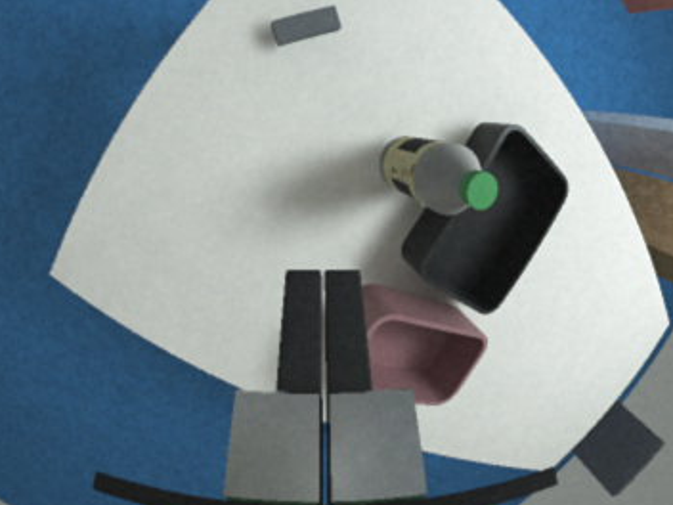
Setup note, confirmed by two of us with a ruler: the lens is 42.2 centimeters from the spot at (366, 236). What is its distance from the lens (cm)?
The depth is 42.2 centimeters.
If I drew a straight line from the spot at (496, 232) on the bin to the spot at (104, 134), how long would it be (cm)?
129.9 centimeters
